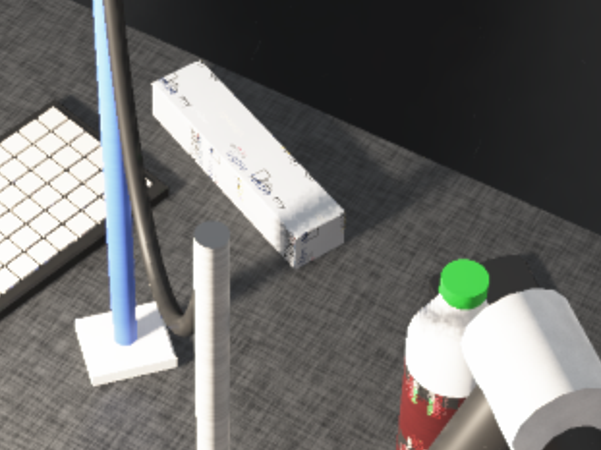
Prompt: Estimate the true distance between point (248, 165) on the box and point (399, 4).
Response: 1.07 metres

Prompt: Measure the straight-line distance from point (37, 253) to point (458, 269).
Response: 0.38 metres

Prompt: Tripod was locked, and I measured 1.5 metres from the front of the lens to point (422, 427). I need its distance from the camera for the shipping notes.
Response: 1.5 metres

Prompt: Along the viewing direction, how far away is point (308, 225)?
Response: 1.66 metres

